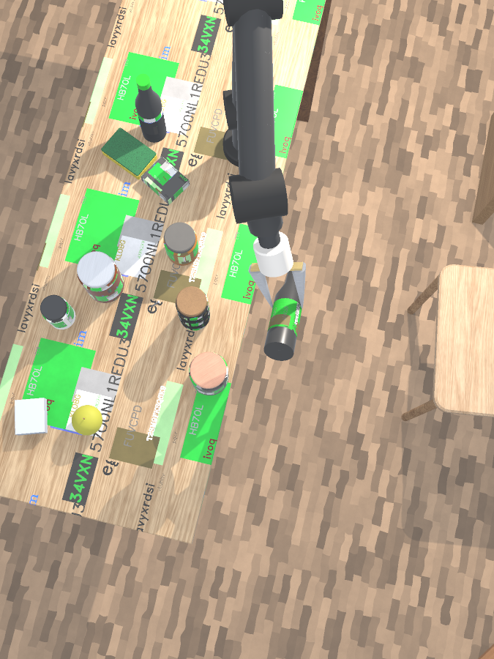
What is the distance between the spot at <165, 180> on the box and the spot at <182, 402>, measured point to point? 53.2 cm
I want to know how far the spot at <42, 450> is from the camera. 164 cm
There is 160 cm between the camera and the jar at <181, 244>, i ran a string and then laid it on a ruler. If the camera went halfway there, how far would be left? 80 cm
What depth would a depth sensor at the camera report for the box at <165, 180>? 170.7 cm
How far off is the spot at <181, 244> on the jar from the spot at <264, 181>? 41.8 cm
